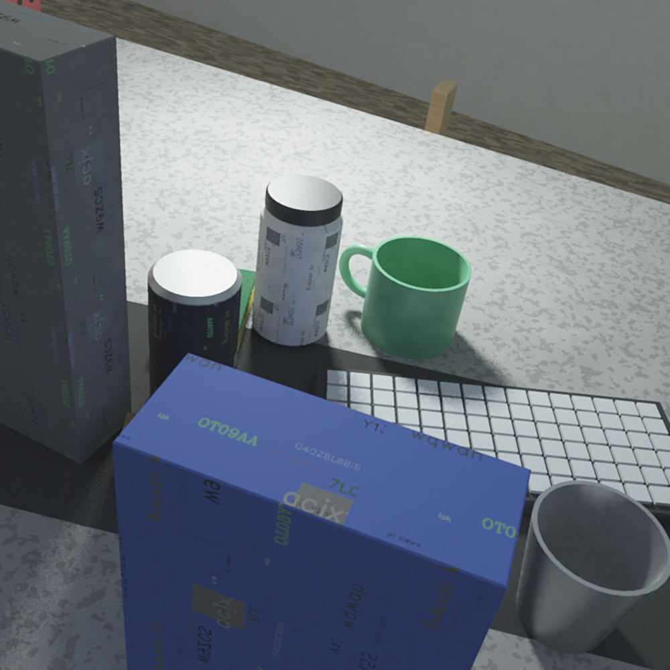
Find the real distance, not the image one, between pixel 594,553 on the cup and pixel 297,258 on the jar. 310 millimetres
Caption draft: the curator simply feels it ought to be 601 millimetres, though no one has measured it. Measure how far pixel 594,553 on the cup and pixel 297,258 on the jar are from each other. 310 millimetres
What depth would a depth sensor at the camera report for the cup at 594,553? 518 millimetres
